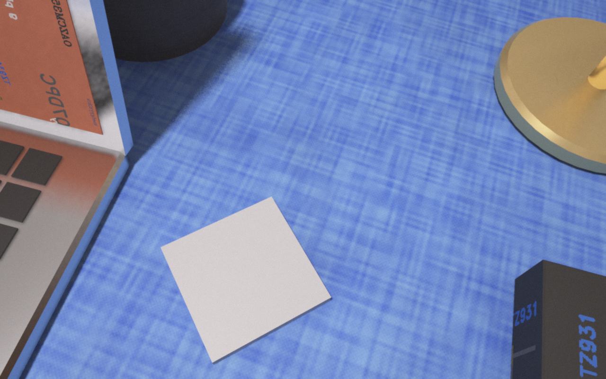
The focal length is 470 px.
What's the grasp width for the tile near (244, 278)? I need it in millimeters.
approximately 55 mm

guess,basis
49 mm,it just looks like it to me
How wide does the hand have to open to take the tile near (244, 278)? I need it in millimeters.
approximately 55 mm

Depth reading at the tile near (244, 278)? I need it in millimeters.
approximately 203 mm

